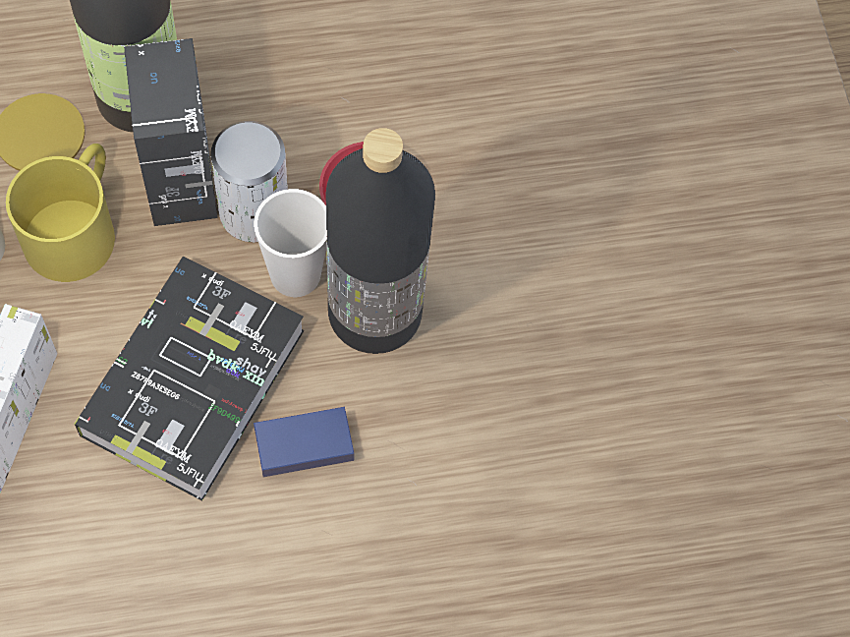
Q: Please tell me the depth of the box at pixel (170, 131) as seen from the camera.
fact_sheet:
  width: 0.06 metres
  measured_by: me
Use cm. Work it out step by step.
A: Actual size = 6.0 cm (from the question)
Opposite edges: (133, 137), (204, 127)
Size in the image = √((204 − 133)² + (137 − 127)²) = 72 px
Focal length ≈ 1630 px
Depth = focal length × actual size ÷ size in the image = 1630 × 6.0 ÷ 72 = 135.8 cm
